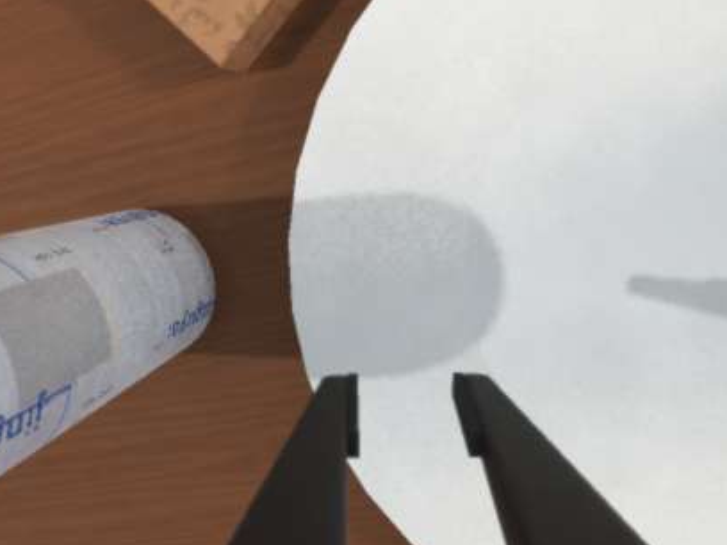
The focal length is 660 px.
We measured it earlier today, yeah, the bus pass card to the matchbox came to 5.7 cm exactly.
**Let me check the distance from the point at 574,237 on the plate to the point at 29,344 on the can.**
~15 cm

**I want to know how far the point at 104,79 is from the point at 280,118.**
~6.4 cm

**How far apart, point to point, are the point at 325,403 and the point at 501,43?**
~12.3 cm

